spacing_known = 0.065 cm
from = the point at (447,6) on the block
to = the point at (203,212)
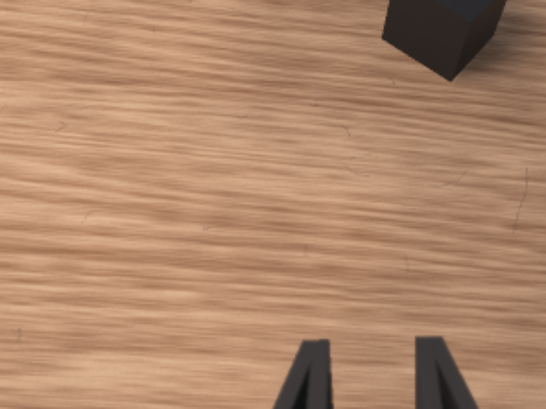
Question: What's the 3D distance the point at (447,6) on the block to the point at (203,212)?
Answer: It looks closer to 10.8 cm, so I'd double-check that 0.065 cm.

